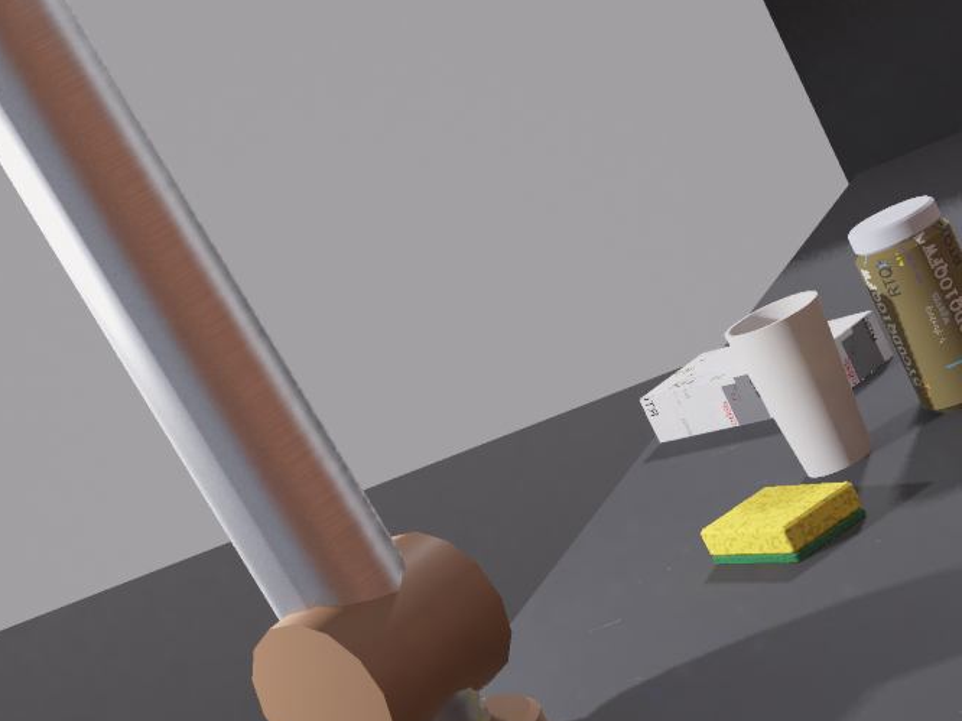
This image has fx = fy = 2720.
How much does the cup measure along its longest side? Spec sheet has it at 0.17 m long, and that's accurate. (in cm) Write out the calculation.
Actual span ≈ 17.0 cm (given)
There's nothing to calculate: the length is 17.0 cm.
